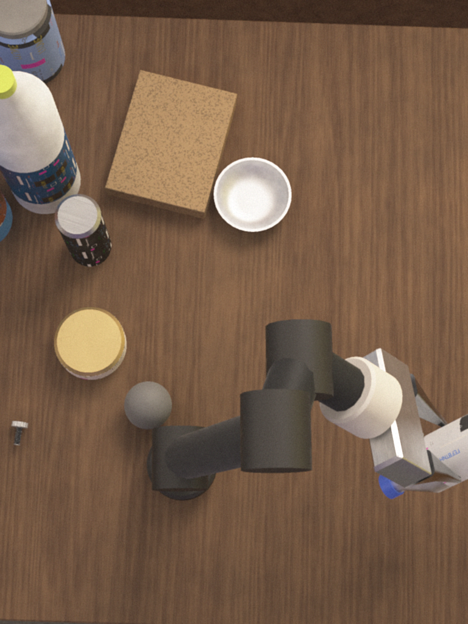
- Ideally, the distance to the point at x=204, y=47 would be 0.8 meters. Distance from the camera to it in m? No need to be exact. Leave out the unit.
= 1.5
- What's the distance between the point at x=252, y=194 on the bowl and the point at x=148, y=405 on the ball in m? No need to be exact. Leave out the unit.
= 0.3
